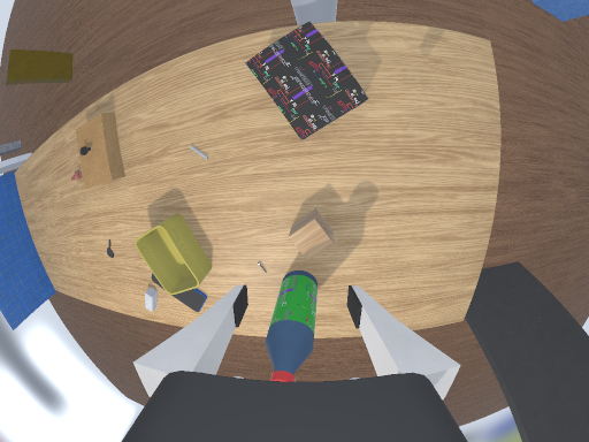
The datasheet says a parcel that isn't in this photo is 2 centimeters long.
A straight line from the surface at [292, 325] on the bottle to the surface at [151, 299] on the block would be 41 centimeters long.
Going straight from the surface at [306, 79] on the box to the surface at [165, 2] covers 141 centimeters.
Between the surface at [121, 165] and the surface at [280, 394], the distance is 51 centimeters.
